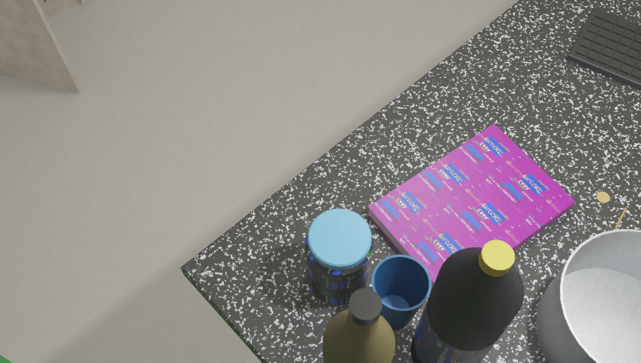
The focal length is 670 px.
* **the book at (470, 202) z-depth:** 96.2 centimeters.
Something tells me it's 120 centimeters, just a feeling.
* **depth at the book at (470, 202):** 96.2 centimeters.
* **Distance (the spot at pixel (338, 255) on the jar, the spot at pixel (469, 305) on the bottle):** 20.2 centimeters.
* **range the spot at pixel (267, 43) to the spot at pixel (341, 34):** 25.2 centimeters.
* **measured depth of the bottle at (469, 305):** 64.6 centimeters.
